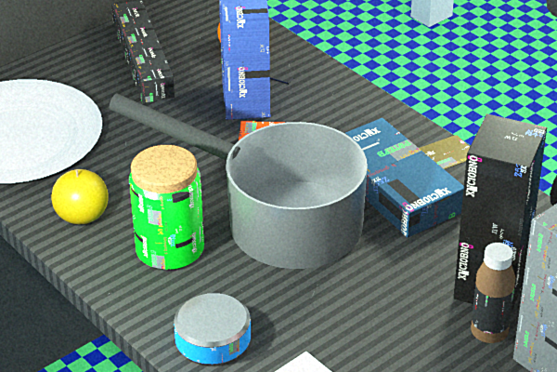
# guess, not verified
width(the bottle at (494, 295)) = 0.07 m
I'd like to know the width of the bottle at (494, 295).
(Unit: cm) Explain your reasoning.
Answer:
Depth ~ 153.0 cm
Edges: (475, 290), (512, 295)
Size in pixels = sqrt((512 - 475)**2 + (295 - 290)**2) = 37 px
Focal length ~ 1390 px
Physical size = depth * size in pixels / focal length = 153.0 * 37 / 1390 = 4.1 cm
